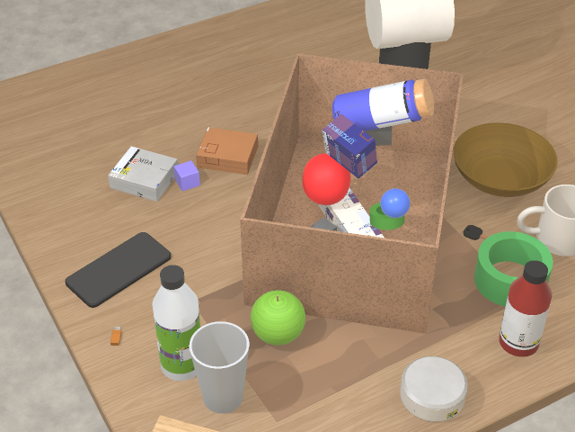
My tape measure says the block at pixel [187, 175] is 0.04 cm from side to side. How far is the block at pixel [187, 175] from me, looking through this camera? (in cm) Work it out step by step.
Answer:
0.04 cm can't be right, so I'll go by the picture.
Actual span: about 3.9 cm
Opposite edges: (175, 179), (198, 172)
Span in pixels = sqrt((198 - 175)^2 + (179 - 172)^2) = 24 px
Focal length: about 1050 px
Distance from the camera = focal length * actual span / span in pixels = 1050 * 3.9 / 24 = 170.6 cm
